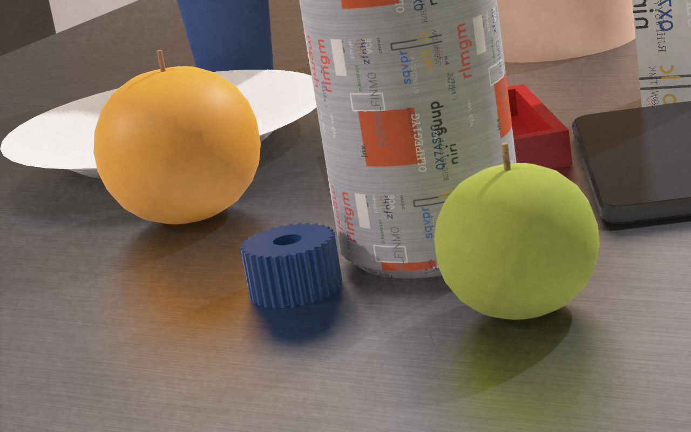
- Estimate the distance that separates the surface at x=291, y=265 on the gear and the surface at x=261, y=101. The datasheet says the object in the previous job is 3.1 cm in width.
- It comes to 31.2 cm.
